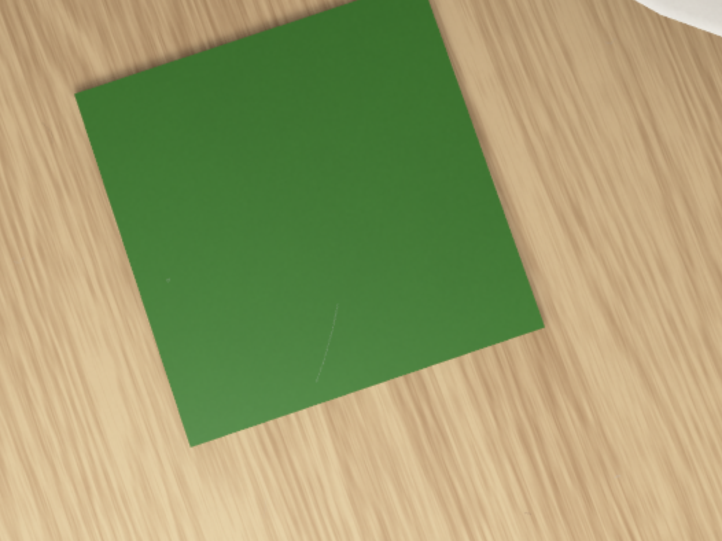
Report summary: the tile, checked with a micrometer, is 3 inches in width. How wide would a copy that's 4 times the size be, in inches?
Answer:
12 inches.
